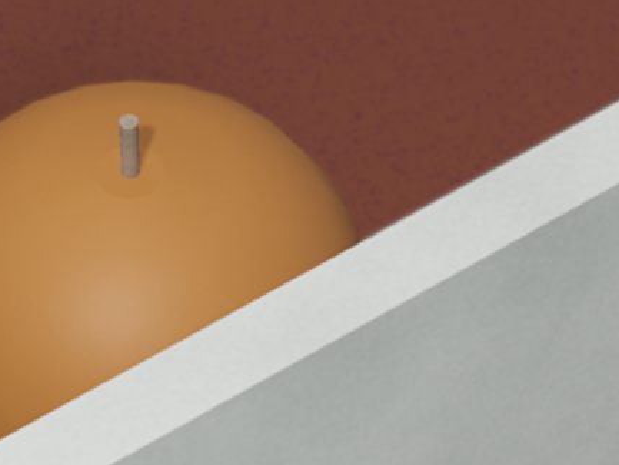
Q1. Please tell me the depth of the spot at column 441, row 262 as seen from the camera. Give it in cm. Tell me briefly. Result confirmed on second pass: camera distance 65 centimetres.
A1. 65 centimetres.

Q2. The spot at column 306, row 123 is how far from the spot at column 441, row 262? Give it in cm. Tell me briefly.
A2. Straight line: 120.2 centimetres.

